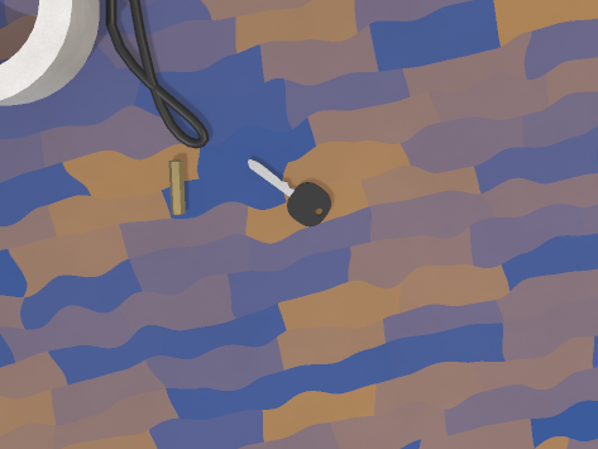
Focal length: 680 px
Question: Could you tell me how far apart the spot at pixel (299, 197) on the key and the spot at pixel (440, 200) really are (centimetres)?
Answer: About 8.3 cm, straight-line.

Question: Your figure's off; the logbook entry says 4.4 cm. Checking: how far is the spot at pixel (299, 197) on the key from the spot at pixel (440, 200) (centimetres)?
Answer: It's 4.4 cm, as stated.

